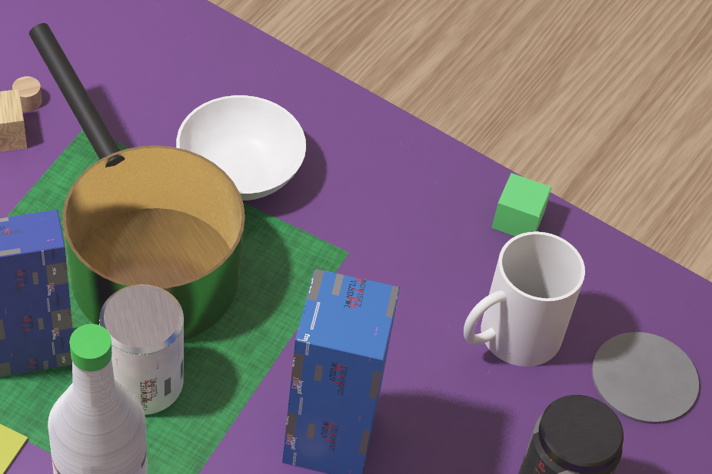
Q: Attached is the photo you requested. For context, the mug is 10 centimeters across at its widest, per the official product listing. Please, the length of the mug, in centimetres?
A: 16.1
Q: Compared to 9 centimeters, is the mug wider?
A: Yes
